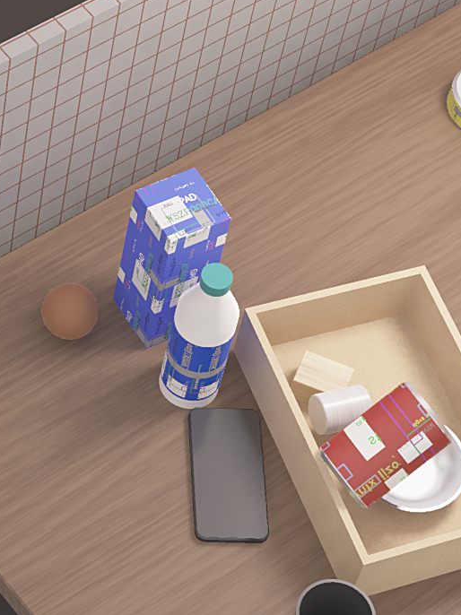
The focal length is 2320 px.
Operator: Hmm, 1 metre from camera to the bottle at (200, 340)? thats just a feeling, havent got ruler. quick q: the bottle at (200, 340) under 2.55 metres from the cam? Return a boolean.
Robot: true
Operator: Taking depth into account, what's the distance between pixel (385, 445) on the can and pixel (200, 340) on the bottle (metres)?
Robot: The distance is about 0.2 metres.
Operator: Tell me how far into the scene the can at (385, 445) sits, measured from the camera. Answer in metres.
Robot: Looks like 2.17 metres.
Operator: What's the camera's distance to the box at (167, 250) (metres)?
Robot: The camera is 2.21 metres from the box at (167, 250).
